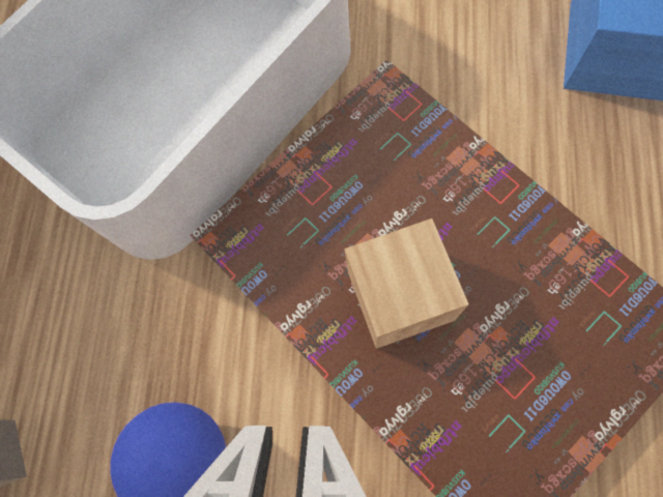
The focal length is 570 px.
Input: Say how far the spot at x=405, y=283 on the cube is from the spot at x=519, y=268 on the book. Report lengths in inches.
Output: 2.3 inches.
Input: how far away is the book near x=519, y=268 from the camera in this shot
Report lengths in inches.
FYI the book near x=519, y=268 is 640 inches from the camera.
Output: About 8.9 inches, going by the photo. Is 640 inches a typo?
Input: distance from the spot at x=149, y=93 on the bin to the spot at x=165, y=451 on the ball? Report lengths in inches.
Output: 6.5 inches.
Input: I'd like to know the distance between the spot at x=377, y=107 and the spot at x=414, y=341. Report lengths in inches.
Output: 4.1 inches.
